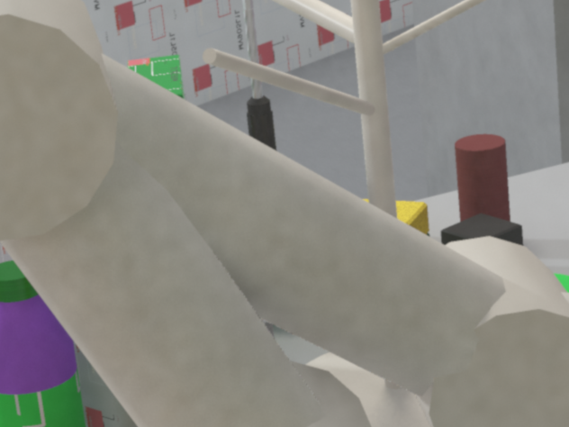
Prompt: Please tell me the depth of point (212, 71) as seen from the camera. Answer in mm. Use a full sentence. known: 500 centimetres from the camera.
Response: In camera coordinates, point (212, 71) has a depth of 5000 mm.

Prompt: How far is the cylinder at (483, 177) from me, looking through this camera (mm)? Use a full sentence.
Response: The distance between the lens and the cylinder at (483, 177) is 1508 mm.

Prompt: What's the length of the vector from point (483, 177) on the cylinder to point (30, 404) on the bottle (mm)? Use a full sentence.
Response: The segment joining point (483, 177) on the cylinder and point (30, 404) on the bottle has a length of 463 mm.

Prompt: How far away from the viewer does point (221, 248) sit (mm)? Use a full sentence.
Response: The distance from the camera to point (221, 248) is 901 mm.

